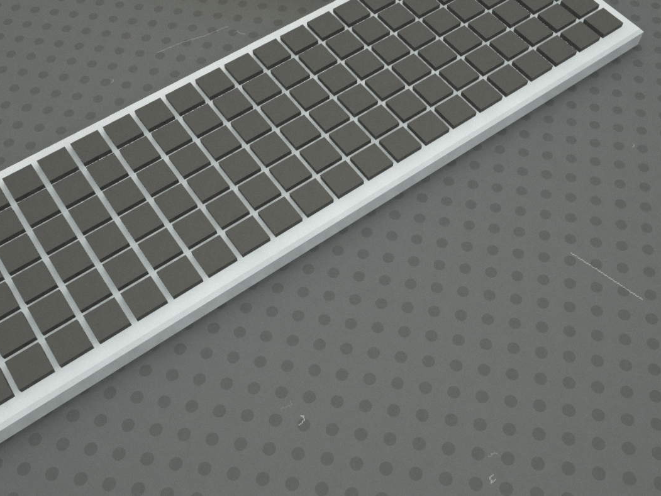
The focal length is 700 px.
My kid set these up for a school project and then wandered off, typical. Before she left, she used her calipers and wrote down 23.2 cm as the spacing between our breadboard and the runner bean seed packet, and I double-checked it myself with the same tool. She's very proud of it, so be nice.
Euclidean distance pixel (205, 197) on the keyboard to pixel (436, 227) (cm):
11.9
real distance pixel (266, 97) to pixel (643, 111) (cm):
21.4
